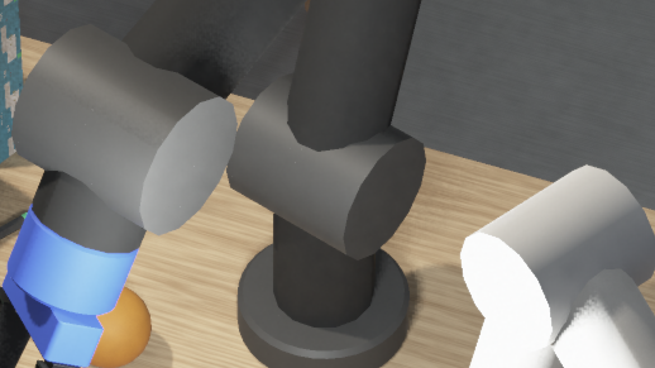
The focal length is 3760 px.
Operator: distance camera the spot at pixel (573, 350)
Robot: about 7.4 feet
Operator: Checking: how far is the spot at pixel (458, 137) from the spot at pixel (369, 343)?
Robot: about 4.2 feet
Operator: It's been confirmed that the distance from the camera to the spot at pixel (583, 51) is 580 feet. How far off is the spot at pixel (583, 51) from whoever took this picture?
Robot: I think there's been a mix-up: it looks like 13.5 feet, not 580 feet.
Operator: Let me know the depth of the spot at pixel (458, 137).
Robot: about 13.2 feet
